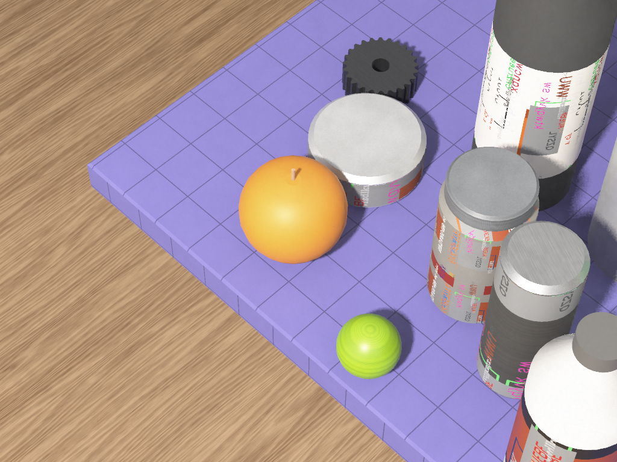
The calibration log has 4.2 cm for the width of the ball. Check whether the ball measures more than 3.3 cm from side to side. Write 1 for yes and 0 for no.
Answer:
1
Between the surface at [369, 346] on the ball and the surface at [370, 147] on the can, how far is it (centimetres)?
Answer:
16.6 cm
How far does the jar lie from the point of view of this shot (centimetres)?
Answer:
84.8 cm
